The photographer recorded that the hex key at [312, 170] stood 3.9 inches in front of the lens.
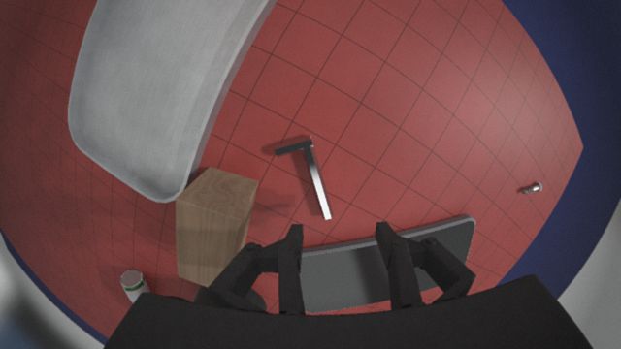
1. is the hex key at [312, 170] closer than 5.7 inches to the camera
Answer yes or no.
yes
